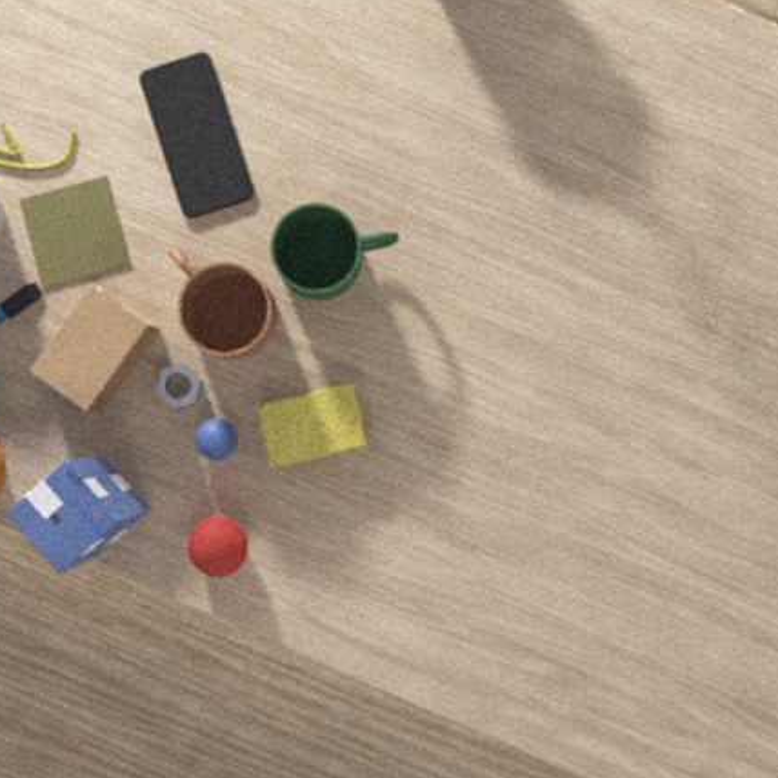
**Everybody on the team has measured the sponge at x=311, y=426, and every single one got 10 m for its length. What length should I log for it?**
I think there's been a mix-up: it looks like 0.09 m, not 10 m.

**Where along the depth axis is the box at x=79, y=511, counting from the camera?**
1.37 m

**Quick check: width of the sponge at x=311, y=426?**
0.06 m

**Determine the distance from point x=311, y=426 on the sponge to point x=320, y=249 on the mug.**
0.17 m

